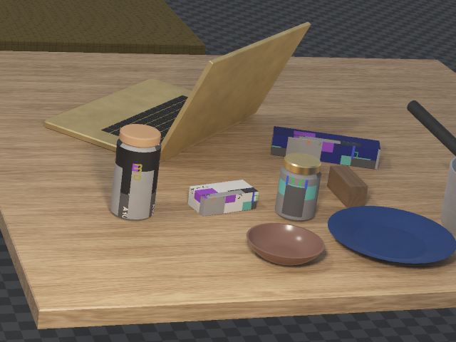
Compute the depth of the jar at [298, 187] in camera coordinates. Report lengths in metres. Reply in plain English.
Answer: Depth: 1.99 m.
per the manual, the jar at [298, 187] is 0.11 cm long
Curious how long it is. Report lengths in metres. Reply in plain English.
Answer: It looks closer to 0.11 m, so I'd double-check that 0.11 cm.
